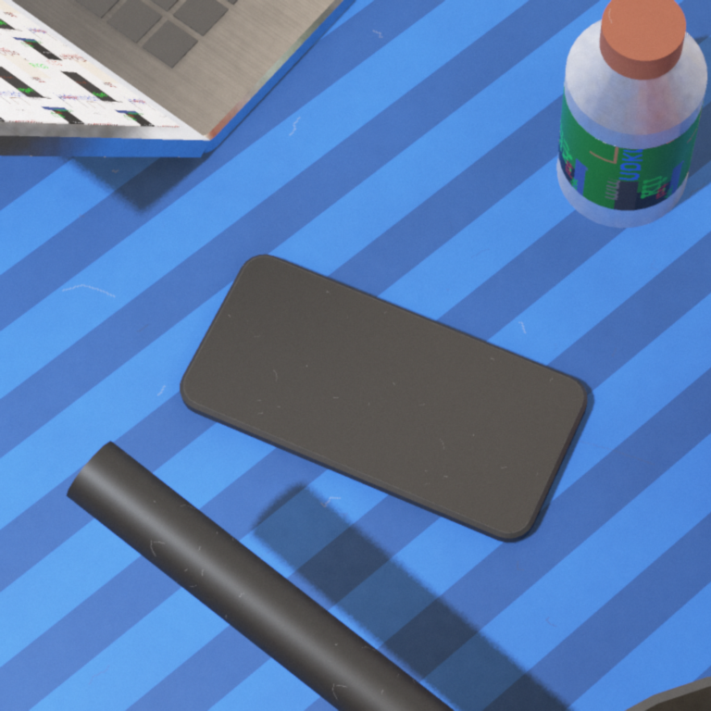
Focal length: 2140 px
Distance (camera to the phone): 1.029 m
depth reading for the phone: 1.029 m.
